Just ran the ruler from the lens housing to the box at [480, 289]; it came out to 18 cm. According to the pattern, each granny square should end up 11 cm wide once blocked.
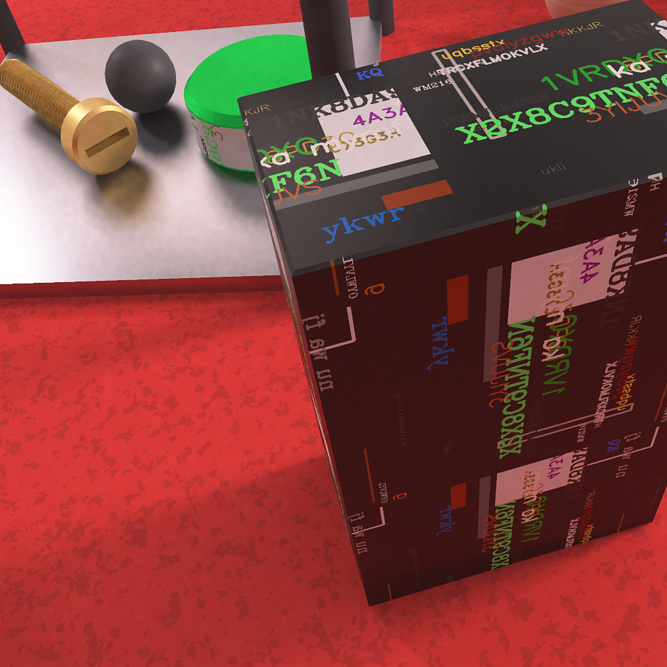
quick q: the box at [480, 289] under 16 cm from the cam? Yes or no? no
